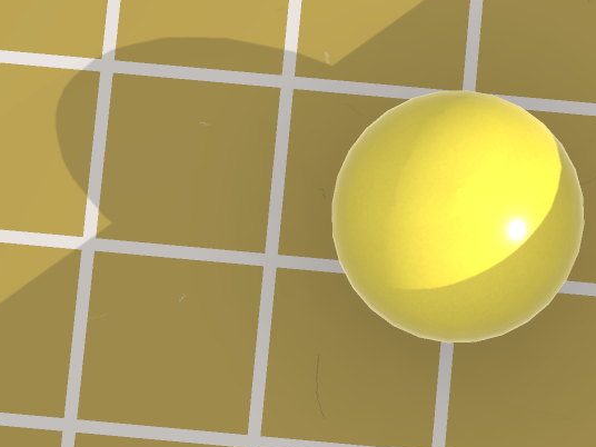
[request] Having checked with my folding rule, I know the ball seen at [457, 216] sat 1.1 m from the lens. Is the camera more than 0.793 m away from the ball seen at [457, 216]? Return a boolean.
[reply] true
